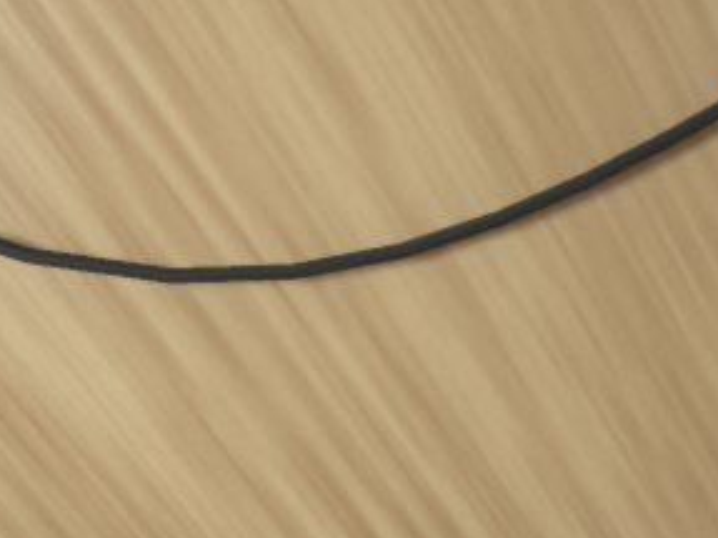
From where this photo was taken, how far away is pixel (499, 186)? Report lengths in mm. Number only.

192

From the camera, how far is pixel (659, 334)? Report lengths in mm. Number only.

195

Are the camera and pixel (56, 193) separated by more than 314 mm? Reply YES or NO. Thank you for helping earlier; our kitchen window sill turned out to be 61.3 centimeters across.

NO

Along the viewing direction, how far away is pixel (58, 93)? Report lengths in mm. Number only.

198

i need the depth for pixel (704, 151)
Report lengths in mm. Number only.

186

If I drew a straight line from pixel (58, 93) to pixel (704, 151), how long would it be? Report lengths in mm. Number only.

152

